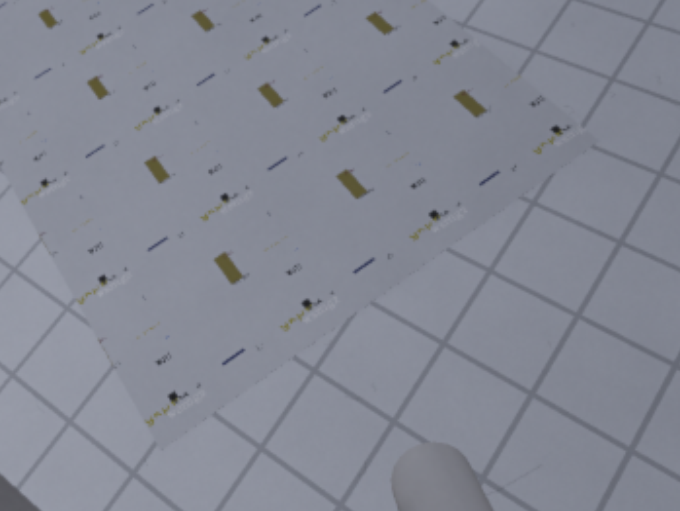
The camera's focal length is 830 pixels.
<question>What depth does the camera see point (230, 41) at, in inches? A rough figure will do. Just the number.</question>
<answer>16</answer>
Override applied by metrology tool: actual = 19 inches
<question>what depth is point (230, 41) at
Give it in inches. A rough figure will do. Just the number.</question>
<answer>19</answer>
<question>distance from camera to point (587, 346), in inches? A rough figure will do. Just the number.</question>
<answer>15</answer>
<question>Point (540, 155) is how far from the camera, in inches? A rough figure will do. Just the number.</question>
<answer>17</answer>
